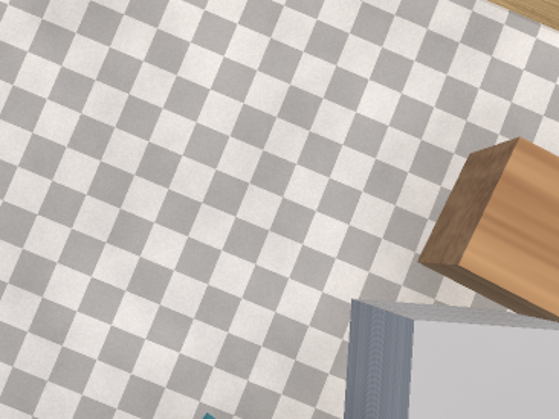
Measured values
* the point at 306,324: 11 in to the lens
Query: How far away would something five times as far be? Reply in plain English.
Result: That would be 55 in.
